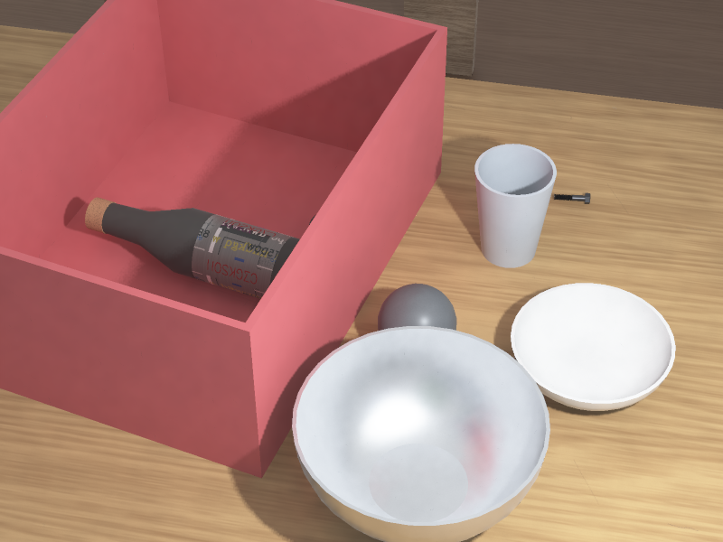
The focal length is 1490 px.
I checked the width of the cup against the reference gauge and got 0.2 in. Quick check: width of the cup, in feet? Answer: About 0.2 feet, going by the photo. Is 0.2 in a typo?
